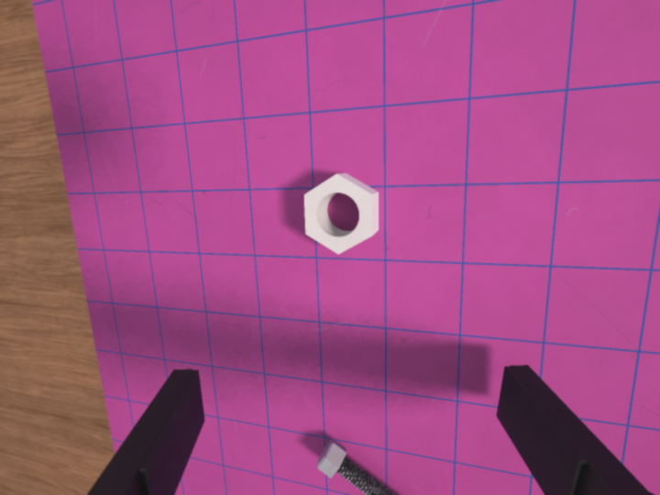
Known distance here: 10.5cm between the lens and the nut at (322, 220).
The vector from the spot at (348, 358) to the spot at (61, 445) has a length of 114.2cm.
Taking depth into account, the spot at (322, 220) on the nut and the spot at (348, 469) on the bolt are 8.3cm apart.
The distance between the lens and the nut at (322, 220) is 10.5cm.
